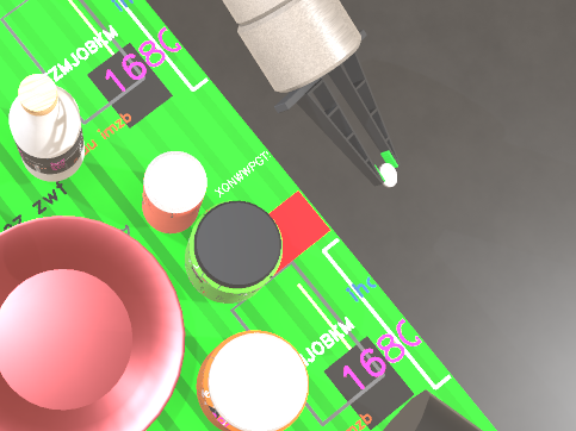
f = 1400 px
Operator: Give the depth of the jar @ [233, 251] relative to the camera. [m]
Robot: 1.168
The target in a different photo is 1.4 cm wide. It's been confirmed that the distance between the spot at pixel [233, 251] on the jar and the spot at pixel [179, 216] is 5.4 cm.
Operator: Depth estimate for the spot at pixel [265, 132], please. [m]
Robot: 1.885
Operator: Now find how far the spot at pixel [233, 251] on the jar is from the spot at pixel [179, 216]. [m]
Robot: 0.054
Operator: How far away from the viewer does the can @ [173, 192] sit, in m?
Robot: 1.124
